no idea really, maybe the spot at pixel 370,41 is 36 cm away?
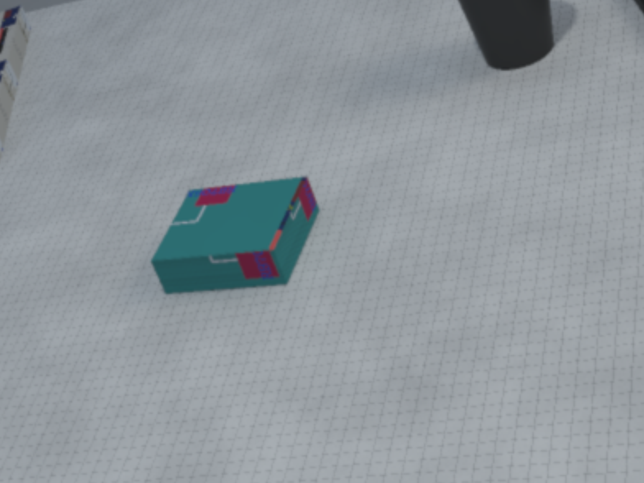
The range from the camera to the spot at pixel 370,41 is 113 cm.
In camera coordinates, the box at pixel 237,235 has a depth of 92 cm.
